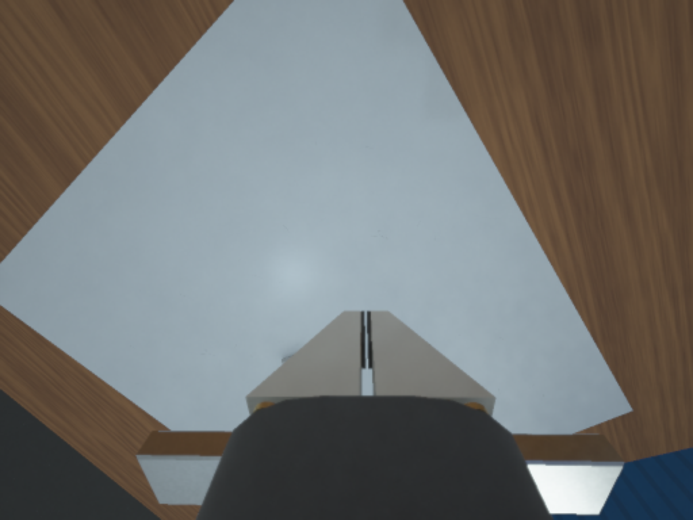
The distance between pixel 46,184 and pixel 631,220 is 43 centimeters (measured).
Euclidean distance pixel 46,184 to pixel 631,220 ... 43 centimeters.
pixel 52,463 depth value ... 203.3 centimeters.
